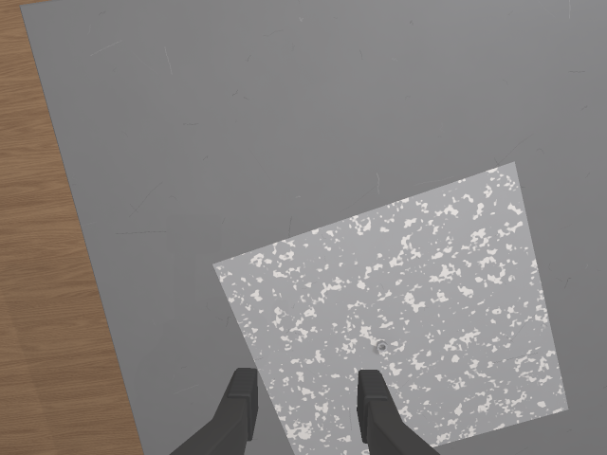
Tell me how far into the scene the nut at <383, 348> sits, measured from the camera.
Depth: 0.364 m.
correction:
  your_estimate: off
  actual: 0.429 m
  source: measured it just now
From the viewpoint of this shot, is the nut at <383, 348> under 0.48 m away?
yes
